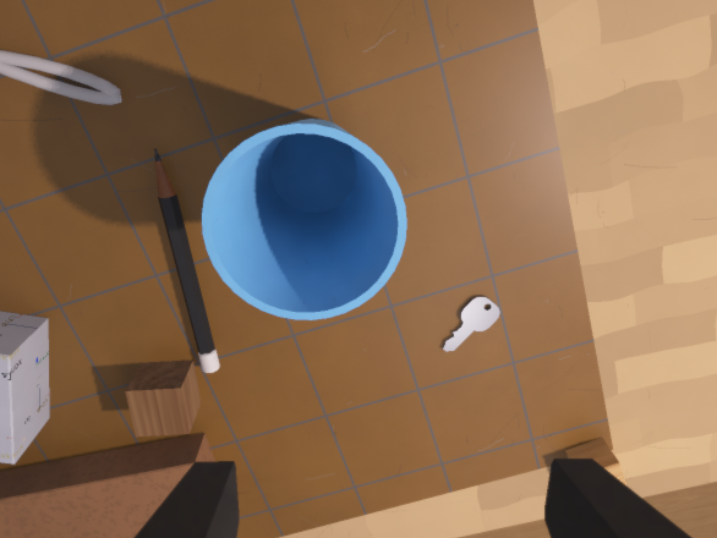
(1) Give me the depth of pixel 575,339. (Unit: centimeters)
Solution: Roughly 32.8 cm.
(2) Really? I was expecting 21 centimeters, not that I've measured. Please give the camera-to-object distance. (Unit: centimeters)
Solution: Roughly 32.8 cm.
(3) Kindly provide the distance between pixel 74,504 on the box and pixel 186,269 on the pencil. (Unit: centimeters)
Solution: Roughly 15.5 cm.
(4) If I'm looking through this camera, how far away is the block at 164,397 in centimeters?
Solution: Roughly 29.8 cm.
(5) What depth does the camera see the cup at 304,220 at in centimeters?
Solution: Roughly 28 cm.
